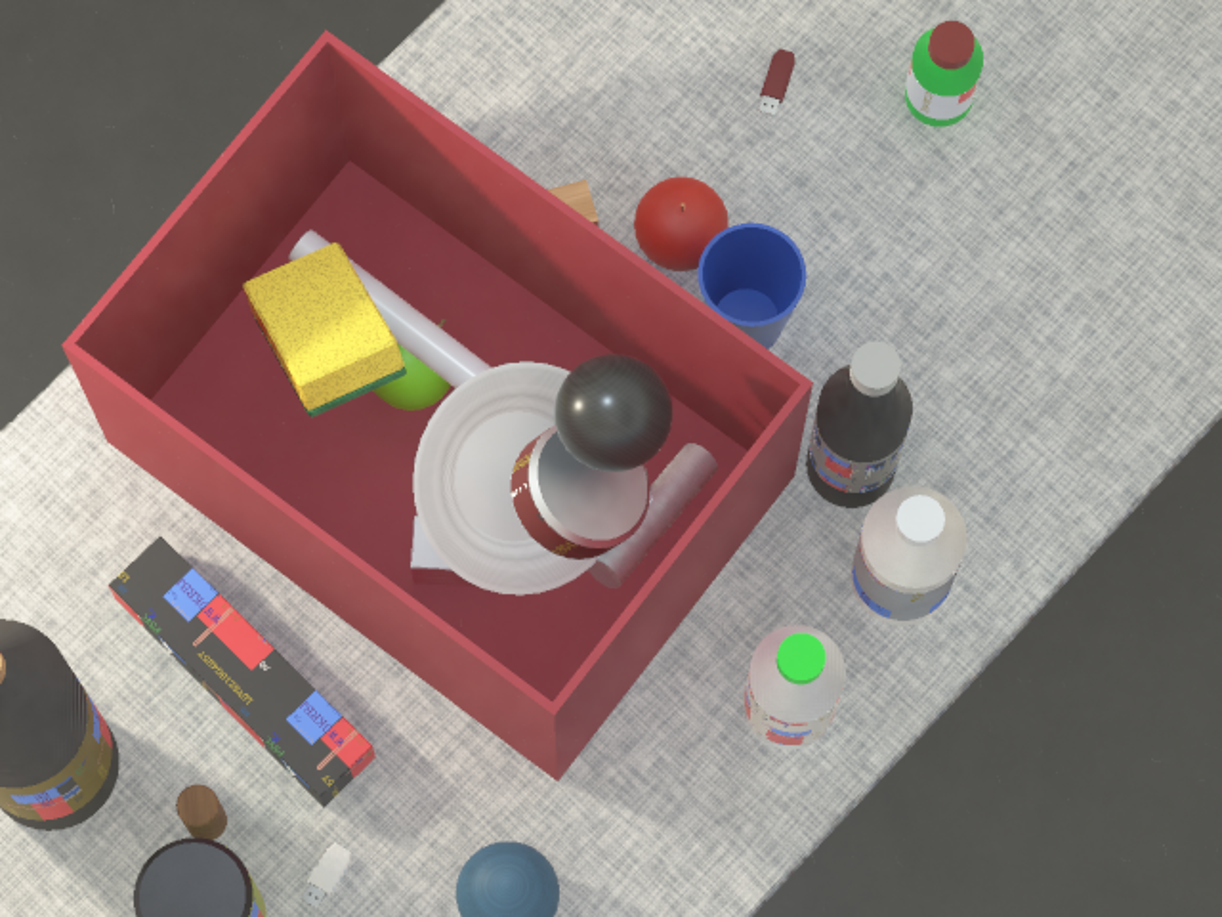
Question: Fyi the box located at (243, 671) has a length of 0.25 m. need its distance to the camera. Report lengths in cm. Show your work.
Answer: Real span = 25.0 cm (from the question)
Opposite edges: (133, 562), (350, 780)
Span in the image = √((350 − 133)² + (780 − 562)²) = 308 px
Focal length ≈ 3700 px
Depth = focal length × real span / span in the image = 3700 × 25.0 / 308 = 300.3 cm
